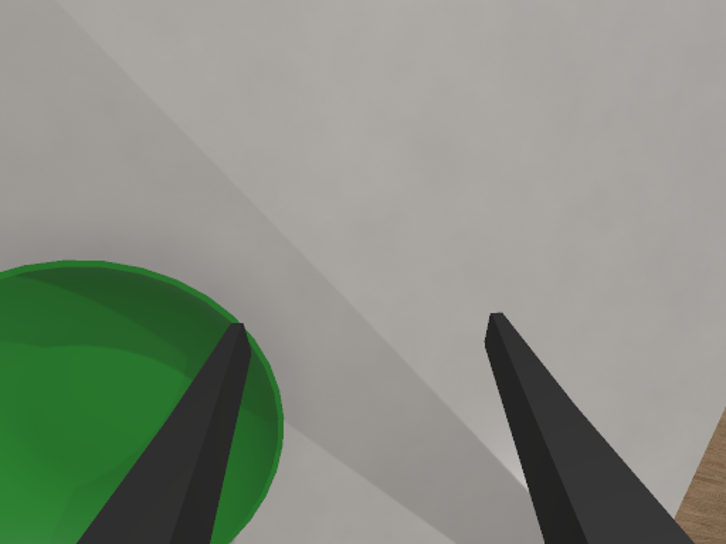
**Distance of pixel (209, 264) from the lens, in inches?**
I'd estimate 9.4 inches.

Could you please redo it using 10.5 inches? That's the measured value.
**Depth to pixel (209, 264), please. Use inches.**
10.5 inches.

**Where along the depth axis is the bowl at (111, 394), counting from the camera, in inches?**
The depth is 10.3 inches.

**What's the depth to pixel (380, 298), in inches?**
11.8 inches from the camera.

